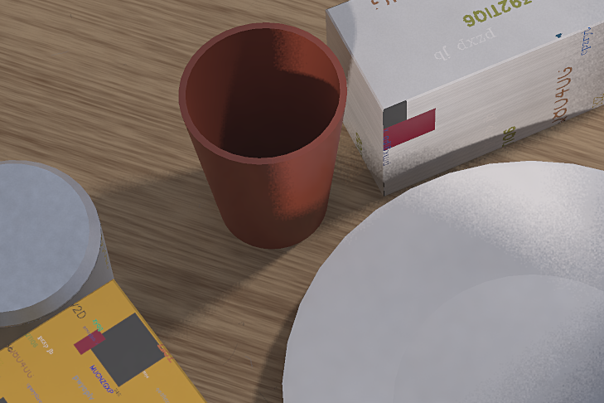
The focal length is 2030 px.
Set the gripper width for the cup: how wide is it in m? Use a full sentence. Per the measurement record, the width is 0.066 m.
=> The width across the cup works out to 0.066 m.
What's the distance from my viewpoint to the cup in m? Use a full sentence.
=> The range from the camera to the cup is 0.91 m.
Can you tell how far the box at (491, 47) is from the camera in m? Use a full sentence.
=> The box at (491, 47) has a depth from the camera of 0.882 m.
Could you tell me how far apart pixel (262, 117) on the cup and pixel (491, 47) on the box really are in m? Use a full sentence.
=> Taking depth into account, pixel (262, 117) on the cup and pixel (491, 47) on the box are 0.11 m apart.
